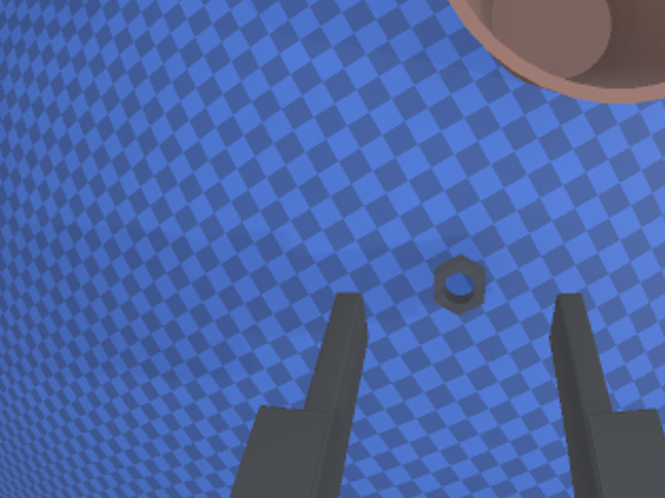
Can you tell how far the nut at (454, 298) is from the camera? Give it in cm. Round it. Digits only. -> 19
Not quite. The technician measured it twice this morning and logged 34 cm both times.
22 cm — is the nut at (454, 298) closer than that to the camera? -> No
